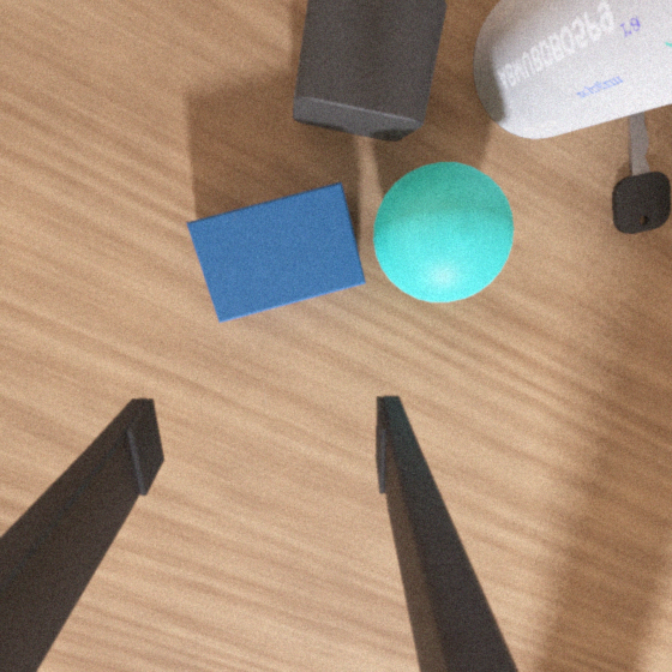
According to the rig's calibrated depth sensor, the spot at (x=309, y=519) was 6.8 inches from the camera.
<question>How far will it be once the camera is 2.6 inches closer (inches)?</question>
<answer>4.2 inches</answer>
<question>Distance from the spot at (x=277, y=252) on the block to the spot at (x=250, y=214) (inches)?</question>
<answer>roughly 0.5 inches</answer>
